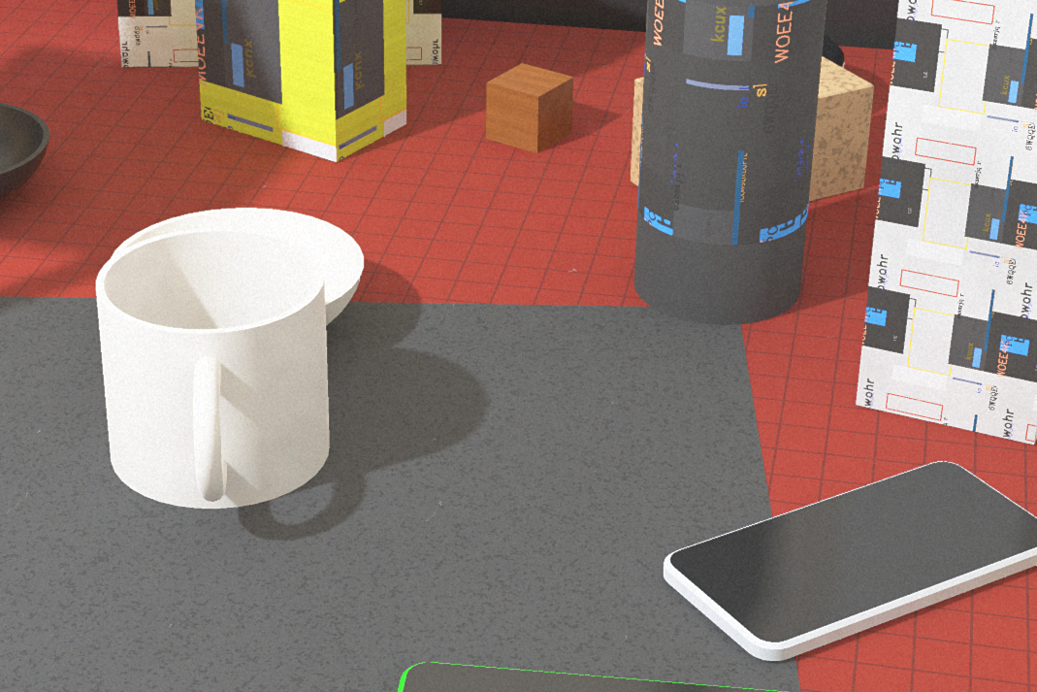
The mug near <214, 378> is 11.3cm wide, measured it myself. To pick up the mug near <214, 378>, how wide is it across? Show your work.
Actual size = 11.3 cm (as stated)
Answer: 11.3 cm
